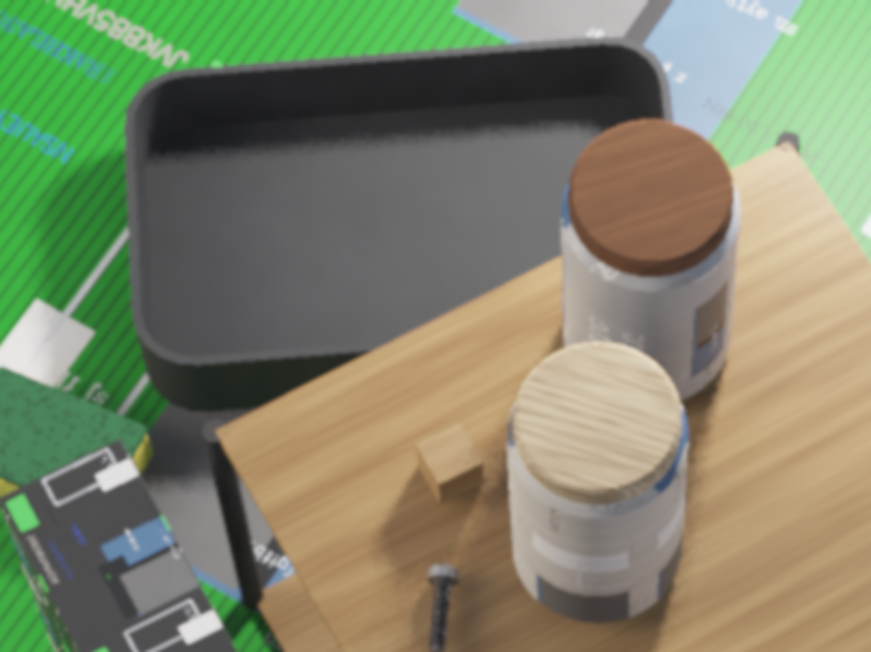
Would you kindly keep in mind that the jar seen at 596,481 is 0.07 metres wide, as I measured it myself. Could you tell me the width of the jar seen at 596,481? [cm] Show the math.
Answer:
True size ≈ 7.0 cm (your figure)
Answer: 7.0 cm
